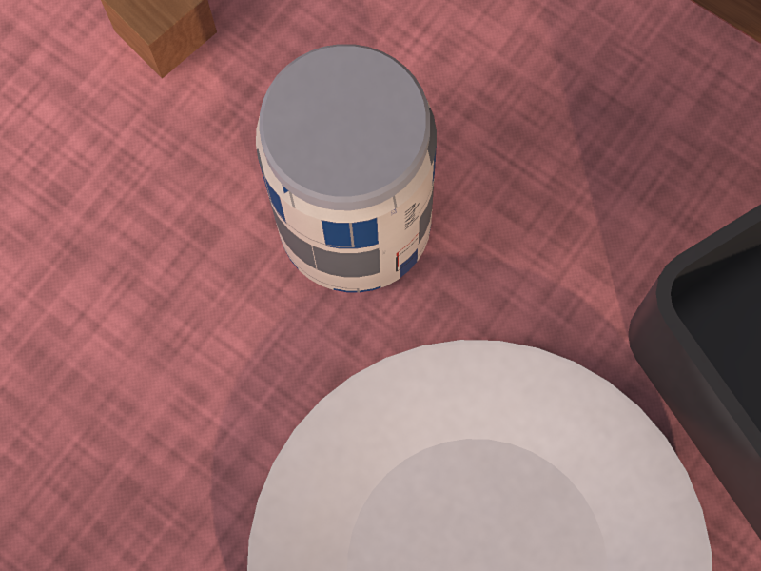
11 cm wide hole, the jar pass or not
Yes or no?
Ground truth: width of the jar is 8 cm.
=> Yes
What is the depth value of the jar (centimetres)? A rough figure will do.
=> The depth is 58 cm.
